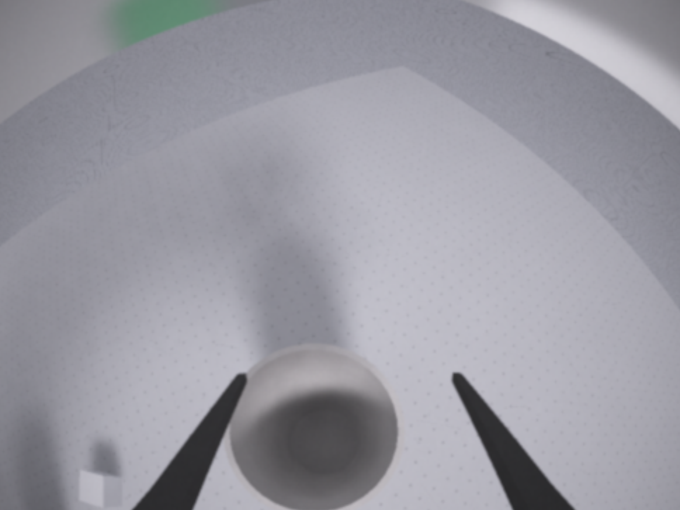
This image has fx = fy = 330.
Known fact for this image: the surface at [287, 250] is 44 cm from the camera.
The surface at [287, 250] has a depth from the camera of 44 cm.
